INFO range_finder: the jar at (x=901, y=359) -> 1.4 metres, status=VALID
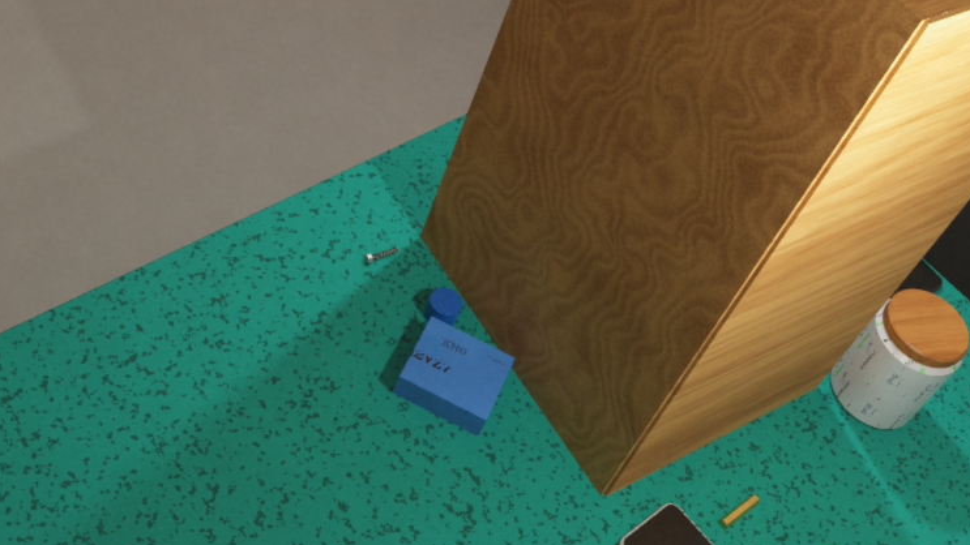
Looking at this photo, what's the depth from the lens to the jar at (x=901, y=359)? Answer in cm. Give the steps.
Distance = 140.0 cm (as stated)
So the depth is 140.0 cm.
